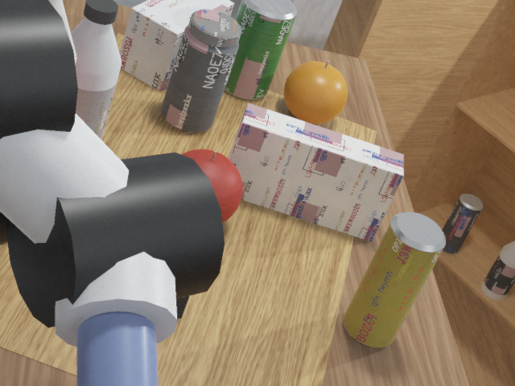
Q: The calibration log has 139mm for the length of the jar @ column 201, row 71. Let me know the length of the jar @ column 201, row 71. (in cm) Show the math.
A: Real span = 13.9 cm, as given
Answer: 13.9 cm
